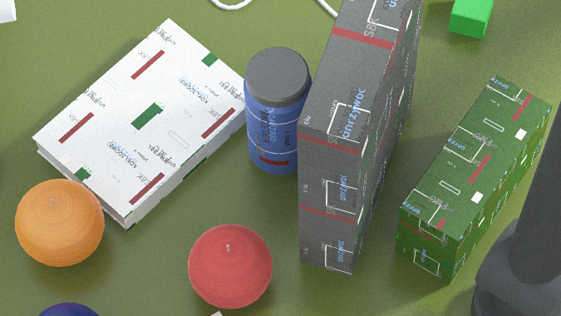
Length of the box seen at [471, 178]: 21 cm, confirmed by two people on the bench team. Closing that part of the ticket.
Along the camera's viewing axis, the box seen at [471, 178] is 152 cm out.
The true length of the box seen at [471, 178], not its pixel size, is 21 cm.
